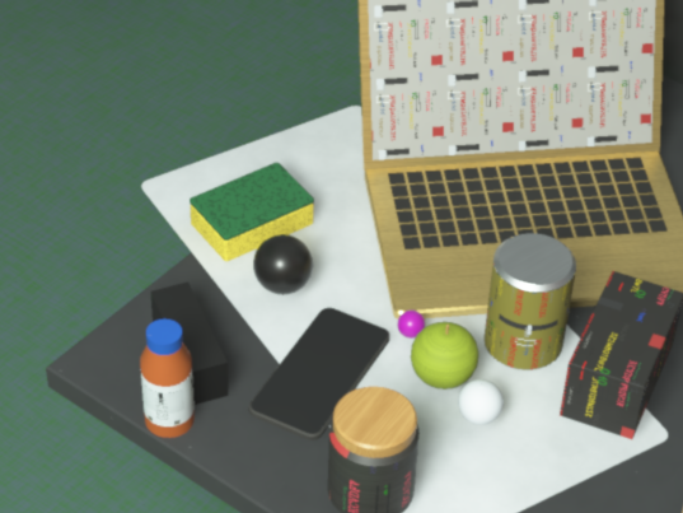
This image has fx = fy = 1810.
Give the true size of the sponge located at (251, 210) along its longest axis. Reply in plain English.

I'd put the sponge located at (251, 210) at 0.11 meters.

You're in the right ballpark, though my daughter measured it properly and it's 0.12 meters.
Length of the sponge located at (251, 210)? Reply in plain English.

You said it's 0.12 meters.

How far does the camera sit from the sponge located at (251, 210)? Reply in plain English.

It's 1.91 meters away.

